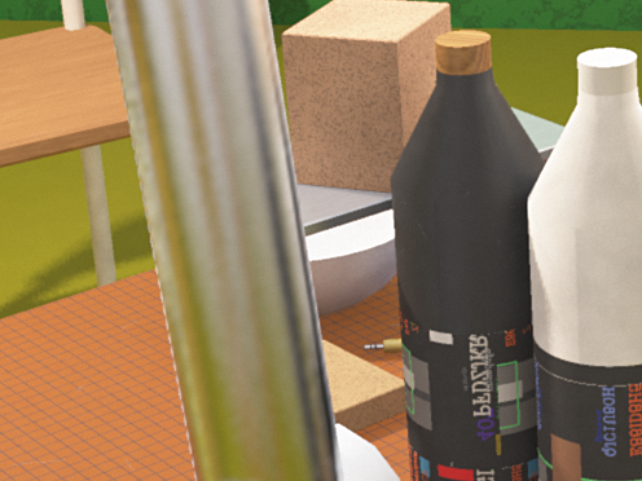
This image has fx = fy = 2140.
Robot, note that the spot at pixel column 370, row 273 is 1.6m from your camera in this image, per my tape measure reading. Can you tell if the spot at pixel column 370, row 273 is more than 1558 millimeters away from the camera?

Yes

